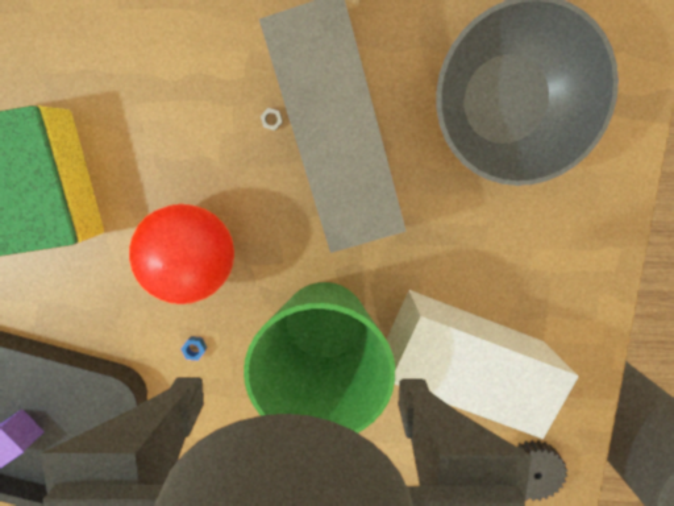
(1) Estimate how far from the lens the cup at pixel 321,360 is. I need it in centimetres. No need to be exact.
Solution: 36cm or so.
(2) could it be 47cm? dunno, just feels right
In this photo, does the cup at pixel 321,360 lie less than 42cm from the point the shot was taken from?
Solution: yes
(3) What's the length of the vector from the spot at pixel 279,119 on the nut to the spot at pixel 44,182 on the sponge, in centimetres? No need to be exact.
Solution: Looks like 15cm.
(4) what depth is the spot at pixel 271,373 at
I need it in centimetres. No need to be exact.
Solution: I'd estimate 31cm.
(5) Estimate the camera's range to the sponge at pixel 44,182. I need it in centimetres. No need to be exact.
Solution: Roughly 29cm from the viewpoint.
